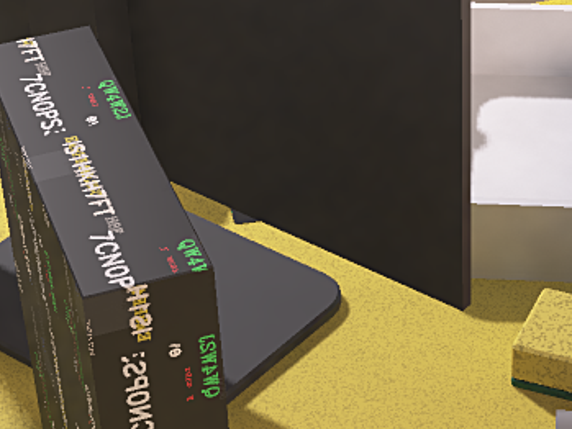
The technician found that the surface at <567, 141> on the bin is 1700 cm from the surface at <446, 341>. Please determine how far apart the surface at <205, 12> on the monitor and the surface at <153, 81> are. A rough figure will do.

8 cm.

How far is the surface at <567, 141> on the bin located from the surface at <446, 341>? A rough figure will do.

That 1700 cm doesn't fit this picture. I'd estimate 23 cm.

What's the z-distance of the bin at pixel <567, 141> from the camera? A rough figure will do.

138 cm.

